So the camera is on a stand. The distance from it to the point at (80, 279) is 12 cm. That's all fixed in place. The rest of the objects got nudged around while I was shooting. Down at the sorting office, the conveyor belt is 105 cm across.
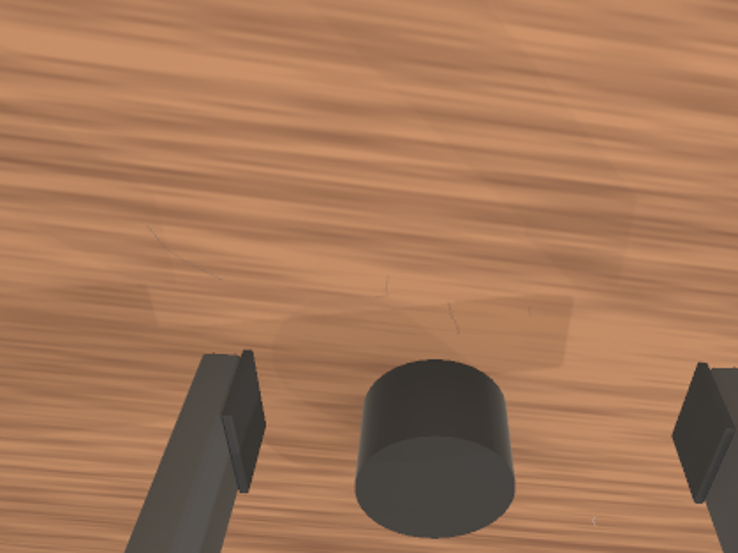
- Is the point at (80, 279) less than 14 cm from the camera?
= Yes
